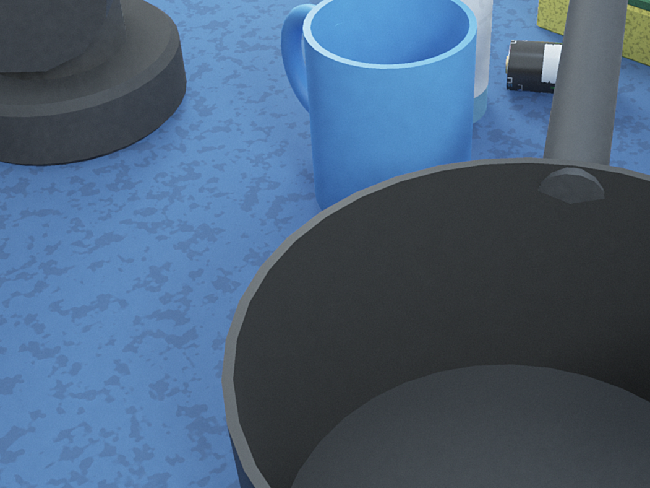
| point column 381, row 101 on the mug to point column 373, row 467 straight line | 144 mm |
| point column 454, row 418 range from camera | 368 mm |
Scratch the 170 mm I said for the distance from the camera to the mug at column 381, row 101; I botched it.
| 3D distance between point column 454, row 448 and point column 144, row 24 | 294 mm |
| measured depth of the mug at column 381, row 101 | 408 mm |
